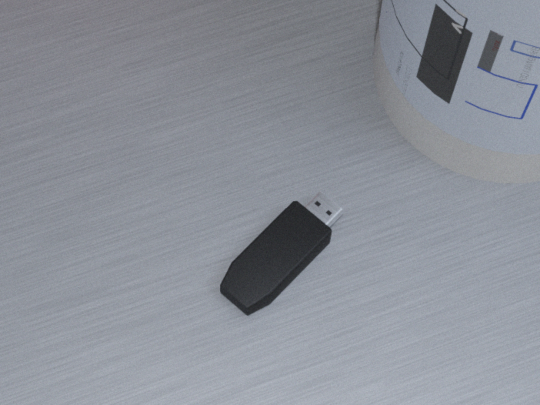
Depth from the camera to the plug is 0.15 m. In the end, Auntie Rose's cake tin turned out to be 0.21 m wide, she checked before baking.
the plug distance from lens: 0.15 m.
